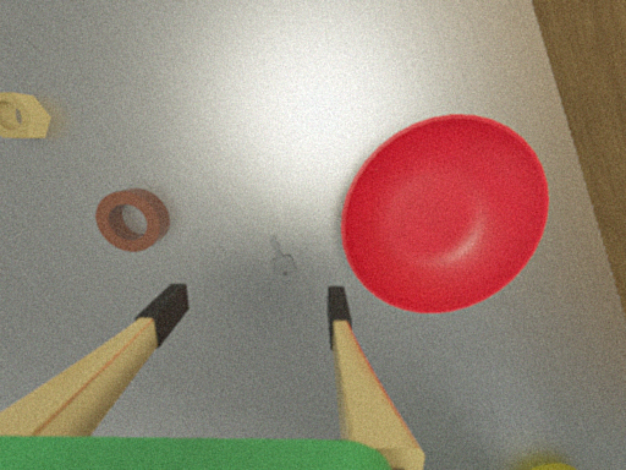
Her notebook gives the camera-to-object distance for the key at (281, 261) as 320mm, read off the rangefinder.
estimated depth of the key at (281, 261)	320mm
